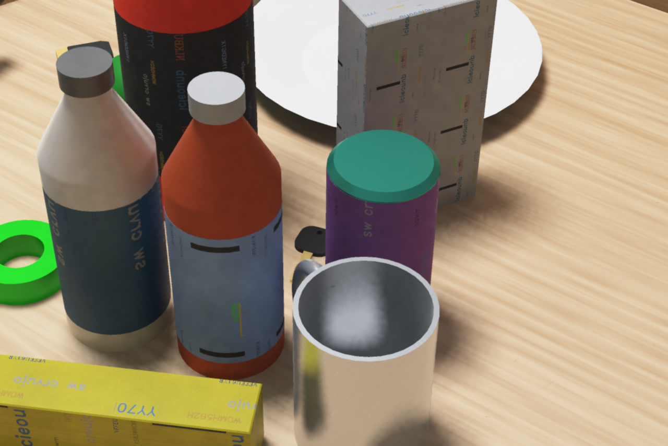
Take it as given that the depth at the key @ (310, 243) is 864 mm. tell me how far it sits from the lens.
I'll go with the given 864 mm.
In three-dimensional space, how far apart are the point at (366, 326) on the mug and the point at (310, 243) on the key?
136 mm
